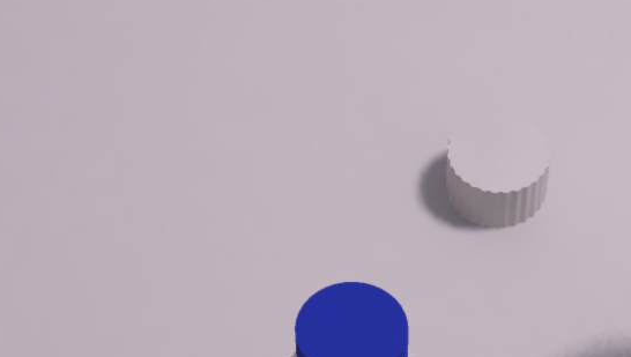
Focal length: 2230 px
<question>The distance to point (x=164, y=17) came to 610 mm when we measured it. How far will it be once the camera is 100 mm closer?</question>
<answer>510 mm</answer>
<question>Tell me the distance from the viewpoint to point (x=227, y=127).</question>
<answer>roughly 587 mm</answer>
